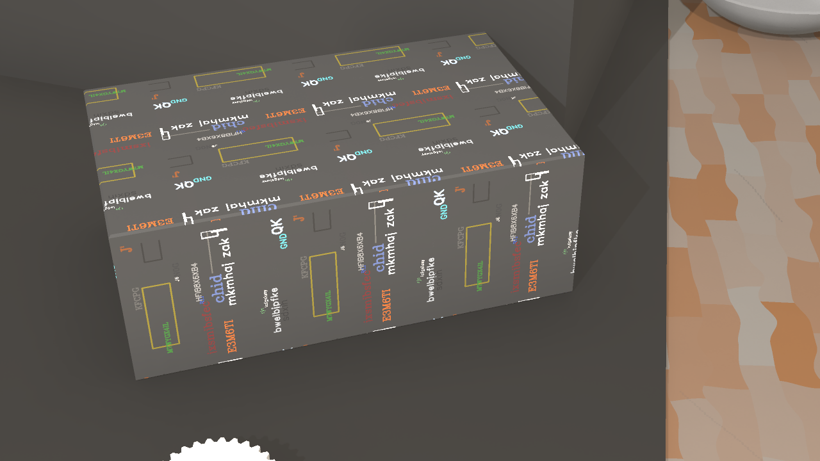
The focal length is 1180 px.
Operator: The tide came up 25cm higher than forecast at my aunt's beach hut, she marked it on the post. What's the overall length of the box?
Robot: ~16.4cm
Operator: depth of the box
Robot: ~39.5cm
